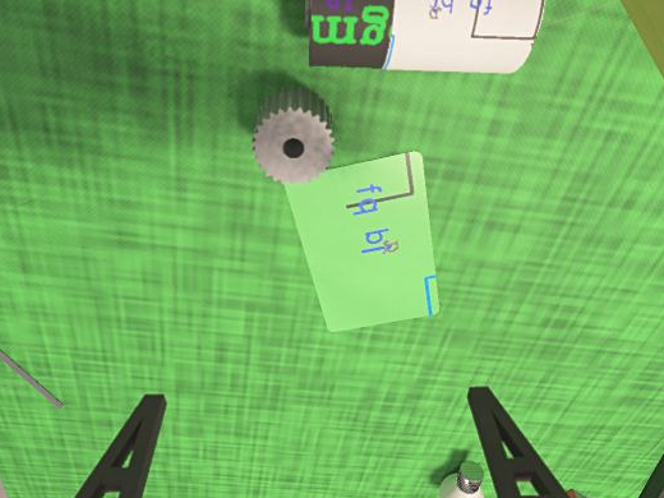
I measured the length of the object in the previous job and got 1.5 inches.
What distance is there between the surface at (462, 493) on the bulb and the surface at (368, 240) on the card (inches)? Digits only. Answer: 7.2
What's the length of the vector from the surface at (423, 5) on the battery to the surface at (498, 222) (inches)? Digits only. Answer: 4.1
